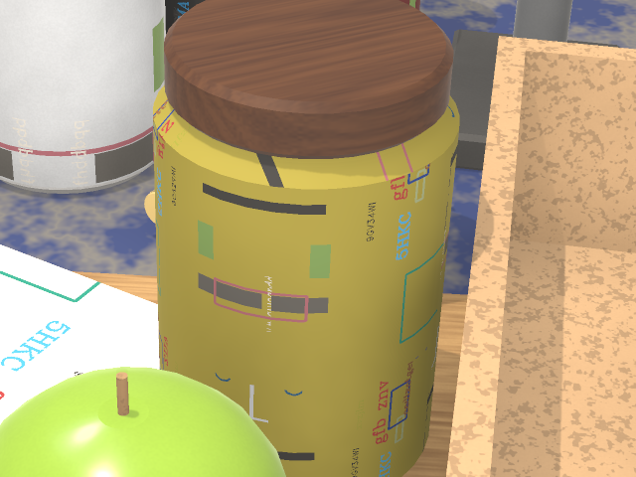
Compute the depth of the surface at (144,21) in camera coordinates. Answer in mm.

519

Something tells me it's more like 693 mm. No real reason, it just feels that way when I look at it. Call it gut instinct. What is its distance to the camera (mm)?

519

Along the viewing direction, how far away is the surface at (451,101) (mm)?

380

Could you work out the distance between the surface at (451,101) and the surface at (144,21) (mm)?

172

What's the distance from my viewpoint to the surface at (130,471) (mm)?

315

